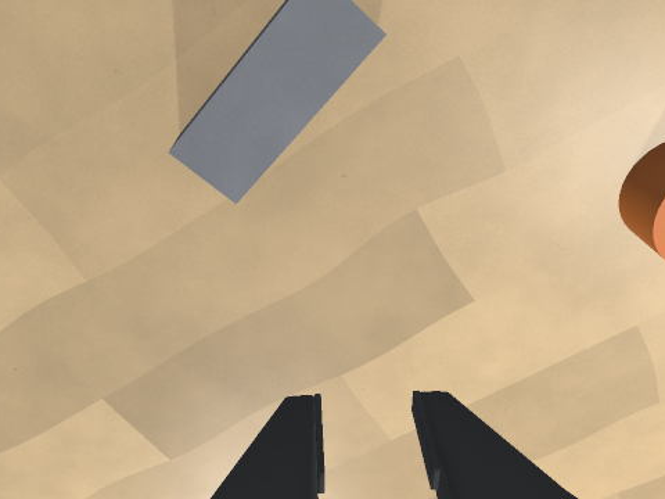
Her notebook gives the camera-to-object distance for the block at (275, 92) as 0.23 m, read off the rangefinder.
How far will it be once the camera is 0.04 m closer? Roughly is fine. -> Going by the figure you gave, it's 0.19 m.
